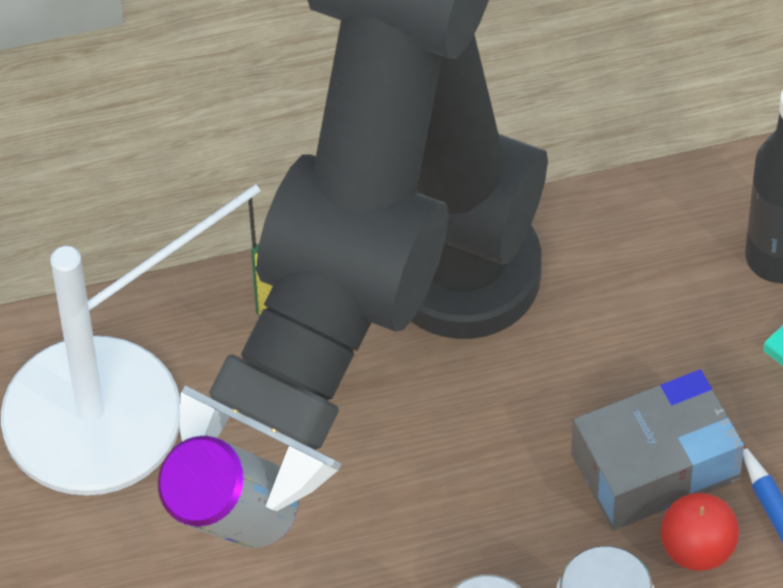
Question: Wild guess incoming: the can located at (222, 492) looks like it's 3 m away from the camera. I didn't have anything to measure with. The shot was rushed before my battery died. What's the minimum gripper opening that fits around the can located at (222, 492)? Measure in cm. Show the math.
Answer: Depth ≈ 267.2 cm
Opposite edges: (210, 533), (245, 450)
Apparent span = √((245 − 210)² + (533 − 450)²) = 90 px
Focal length ≈ 3730 px
Physical span = depth × apparent span ÷ focal length = 267.2 × 90 ÷ 3730 = 6.4 cm
